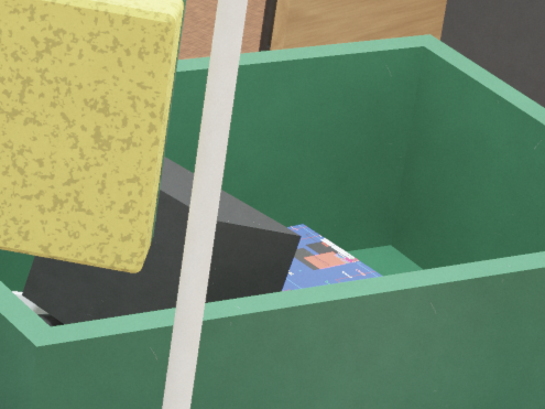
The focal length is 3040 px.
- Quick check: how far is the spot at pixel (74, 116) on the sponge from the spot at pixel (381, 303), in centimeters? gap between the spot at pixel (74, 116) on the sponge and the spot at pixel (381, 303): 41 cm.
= 41
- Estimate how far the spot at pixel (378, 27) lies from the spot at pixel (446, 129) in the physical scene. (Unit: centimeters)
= 107
